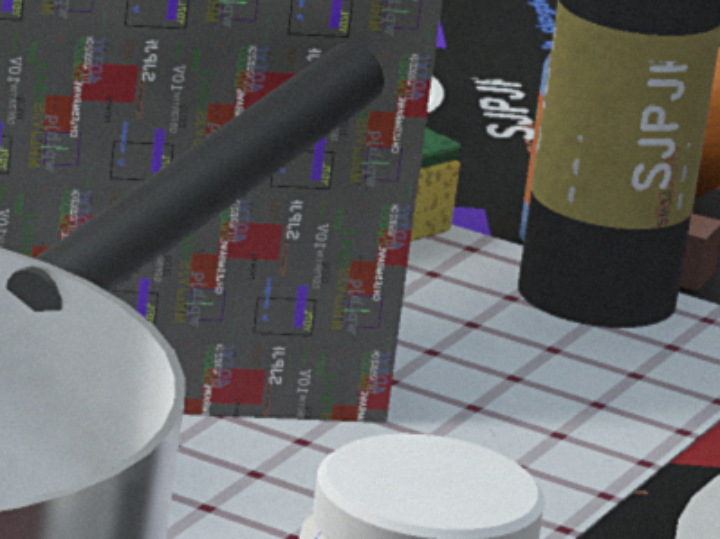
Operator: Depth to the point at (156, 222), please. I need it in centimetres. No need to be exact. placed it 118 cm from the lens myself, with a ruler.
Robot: 118
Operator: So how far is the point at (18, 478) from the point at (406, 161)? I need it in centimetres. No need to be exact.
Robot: 21
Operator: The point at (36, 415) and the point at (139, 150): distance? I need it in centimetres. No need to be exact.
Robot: 16
